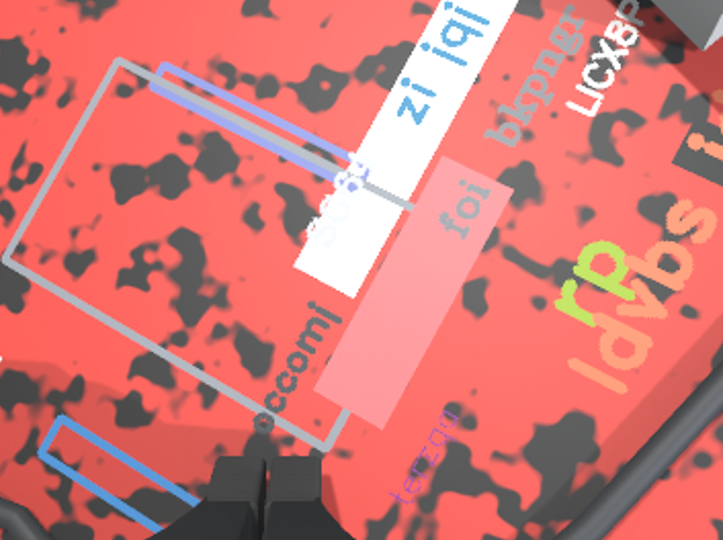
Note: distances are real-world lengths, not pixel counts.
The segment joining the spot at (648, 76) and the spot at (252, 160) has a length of 7cm.
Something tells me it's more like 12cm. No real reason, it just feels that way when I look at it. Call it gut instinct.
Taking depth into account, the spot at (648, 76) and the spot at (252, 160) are 7cm apart.
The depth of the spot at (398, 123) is 15cm.
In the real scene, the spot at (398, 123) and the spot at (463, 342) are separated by 4cm, point to point.
